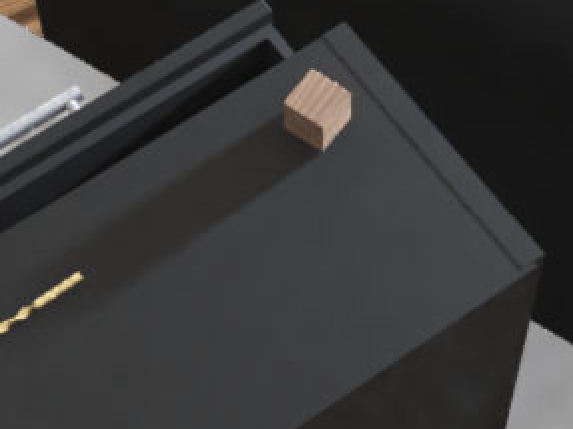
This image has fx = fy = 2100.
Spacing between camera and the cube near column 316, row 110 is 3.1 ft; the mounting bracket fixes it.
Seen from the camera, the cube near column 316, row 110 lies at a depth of 3.1 ft.
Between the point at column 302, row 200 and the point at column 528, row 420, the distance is 1.3 ft.
